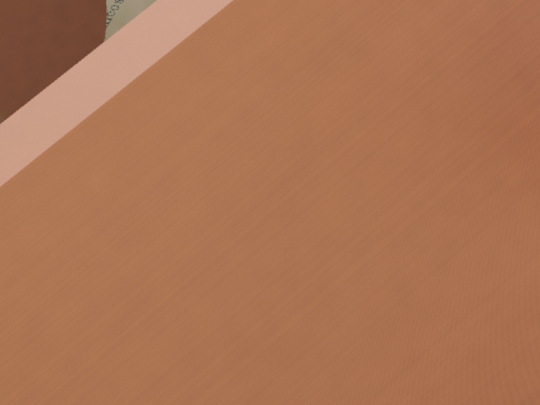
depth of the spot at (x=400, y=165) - 144 cm
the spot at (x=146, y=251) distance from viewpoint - 136 cm
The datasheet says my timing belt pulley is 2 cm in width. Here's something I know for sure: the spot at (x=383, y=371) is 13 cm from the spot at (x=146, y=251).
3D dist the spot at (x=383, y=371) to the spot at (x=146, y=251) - 13 cm
